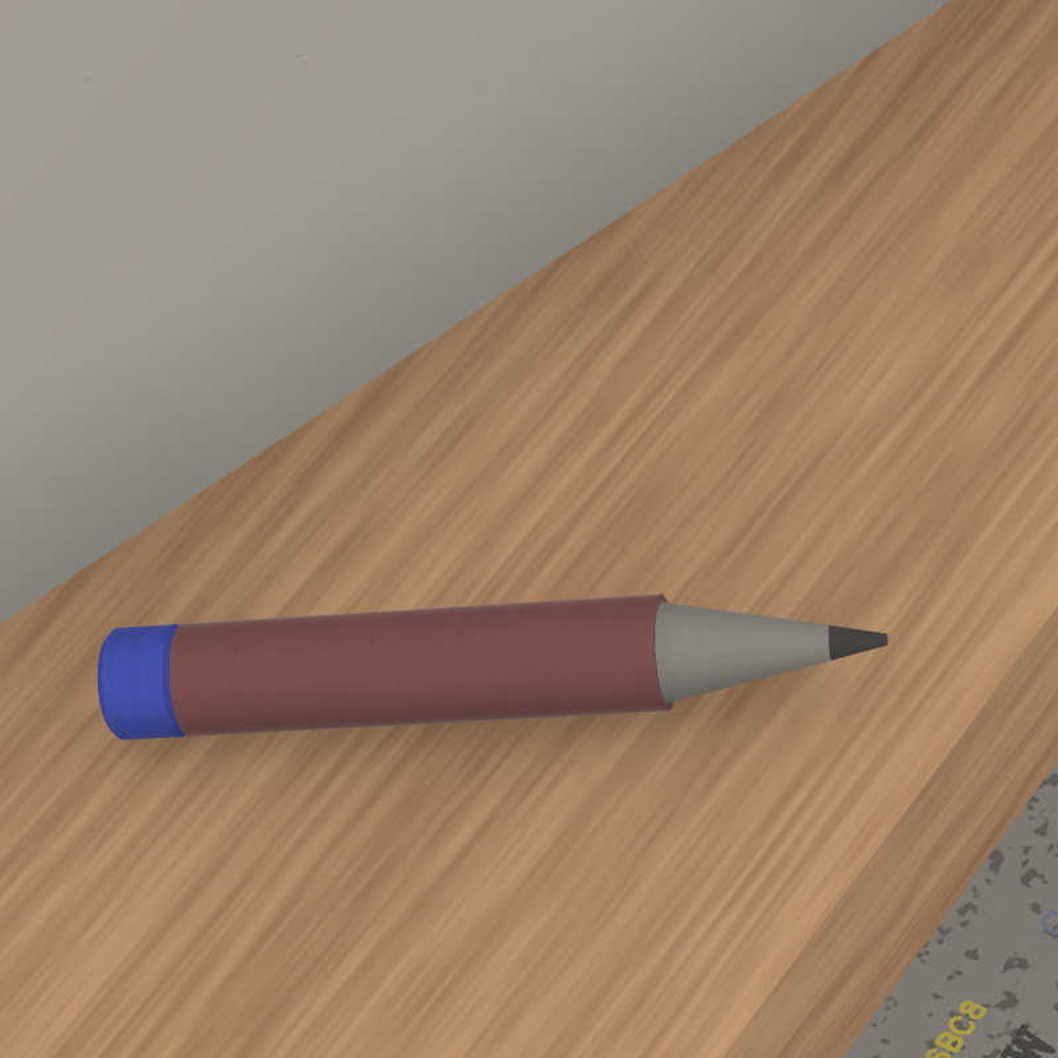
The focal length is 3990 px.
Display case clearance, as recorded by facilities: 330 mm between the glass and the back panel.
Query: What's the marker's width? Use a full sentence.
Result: The physical width of the marker comes out to 15 mm.
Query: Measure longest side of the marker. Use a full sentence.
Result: Along its longest axis, the marker measures 105 mm.
